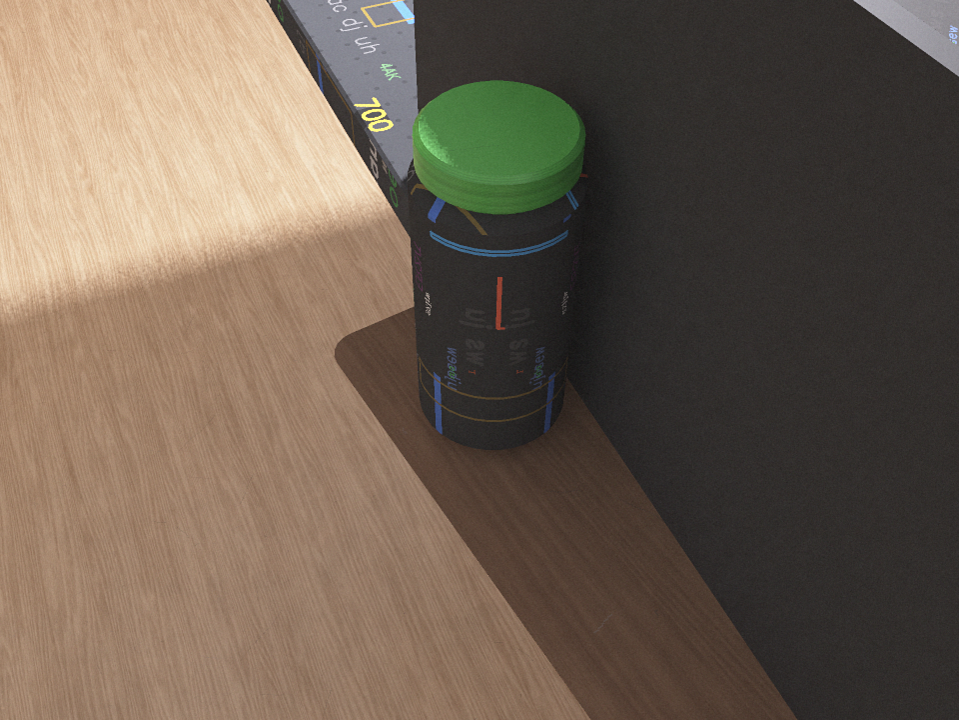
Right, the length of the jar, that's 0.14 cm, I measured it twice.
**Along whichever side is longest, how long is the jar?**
About 0.141 m, going by the photo. Is 0.14 cm a typo?

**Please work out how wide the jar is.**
My estimate is 0.057 m.

